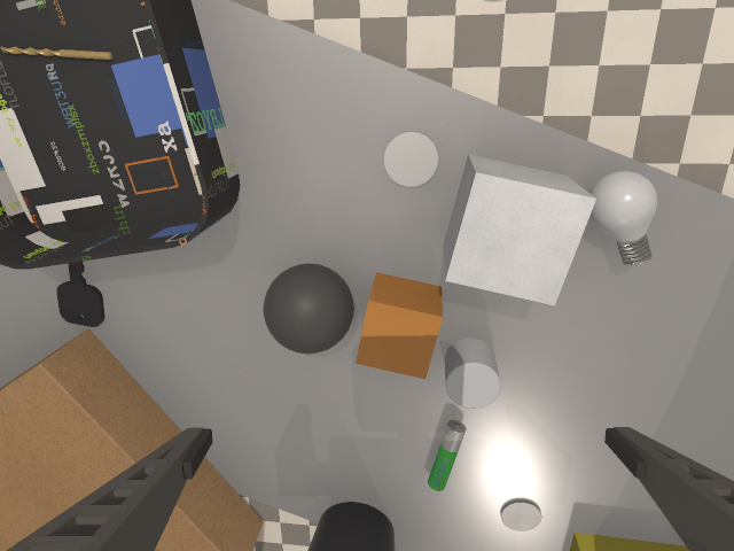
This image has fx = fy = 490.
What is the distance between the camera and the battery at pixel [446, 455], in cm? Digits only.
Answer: 26.9
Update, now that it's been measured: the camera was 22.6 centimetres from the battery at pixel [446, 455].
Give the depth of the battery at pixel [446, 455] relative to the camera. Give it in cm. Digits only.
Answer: 22.6
